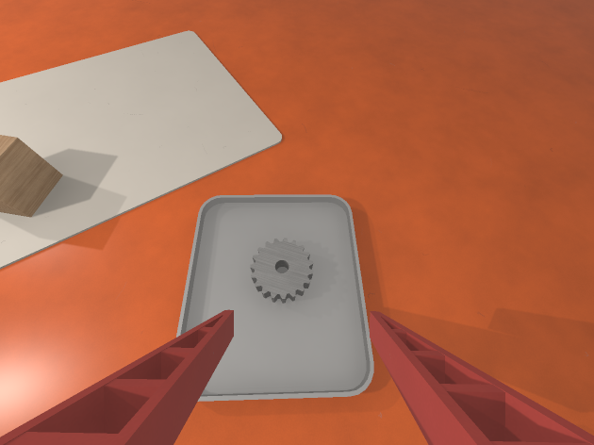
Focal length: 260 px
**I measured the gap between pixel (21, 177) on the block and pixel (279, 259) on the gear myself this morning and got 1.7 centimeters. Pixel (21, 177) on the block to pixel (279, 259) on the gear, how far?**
That 1.7 centimeters doesn't fit this picture. I'd estimate 24.4 centimeters.

